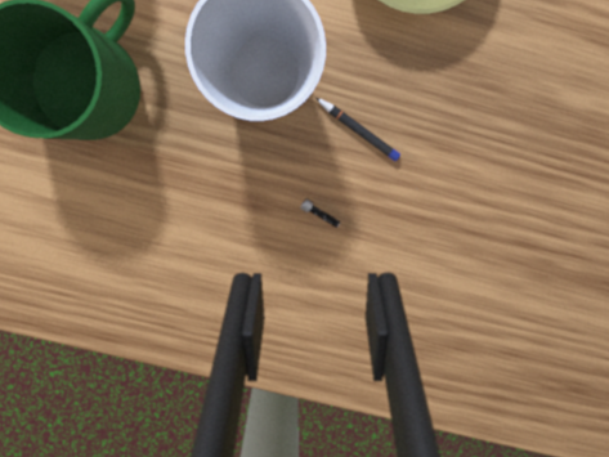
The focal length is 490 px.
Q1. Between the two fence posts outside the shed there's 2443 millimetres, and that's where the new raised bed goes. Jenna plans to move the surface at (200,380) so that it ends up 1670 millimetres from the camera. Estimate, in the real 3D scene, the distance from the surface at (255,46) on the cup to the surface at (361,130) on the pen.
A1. about 110 millimetres

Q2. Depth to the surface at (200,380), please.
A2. about 1171 millimetres

